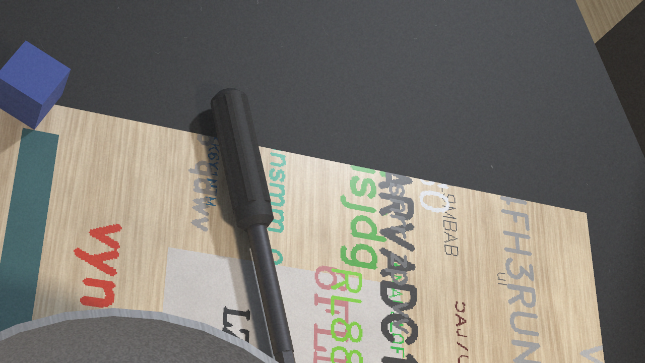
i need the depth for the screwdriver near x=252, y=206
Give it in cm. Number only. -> 47
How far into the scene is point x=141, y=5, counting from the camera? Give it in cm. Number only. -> 51.7
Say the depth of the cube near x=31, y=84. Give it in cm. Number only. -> 44.8
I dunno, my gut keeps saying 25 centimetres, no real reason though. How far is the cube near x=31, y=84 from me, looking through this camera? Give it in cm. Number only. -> 44.8
